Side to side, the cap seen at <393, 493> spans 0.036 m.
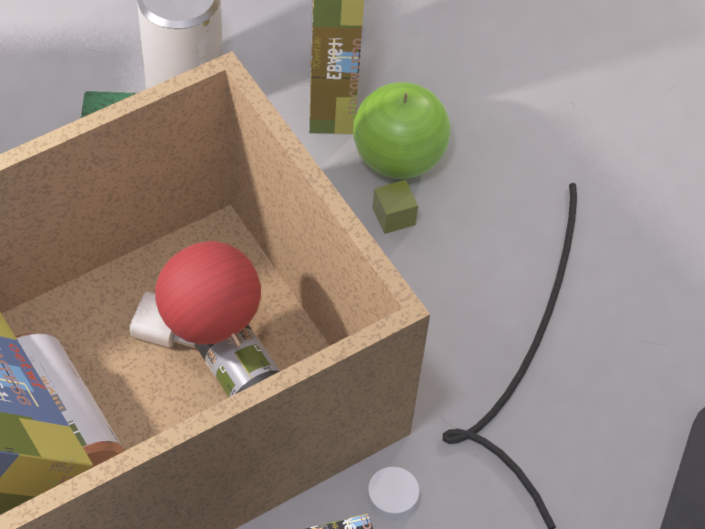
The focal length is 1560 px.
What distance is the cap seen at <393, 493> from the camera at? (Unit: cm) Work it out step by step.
Real span ≈ 3.6 cm (given)
Opposite edges: (368, 493), (418, 493)
Span in the image = 418 − 368 = 50 px
Distance from the camera = focal length × real span ÷ span in the image = 1560 × 3.6 ÷ 50 = 112.3 cm
